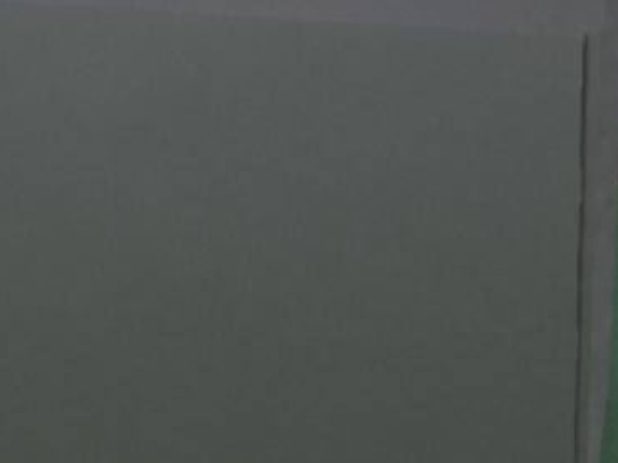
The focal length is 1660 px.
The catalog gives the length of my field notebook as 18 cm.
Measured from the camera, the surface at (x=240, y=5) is 75.4 cm away.
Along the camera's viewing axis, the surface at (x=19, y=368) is 100.4 cm out.
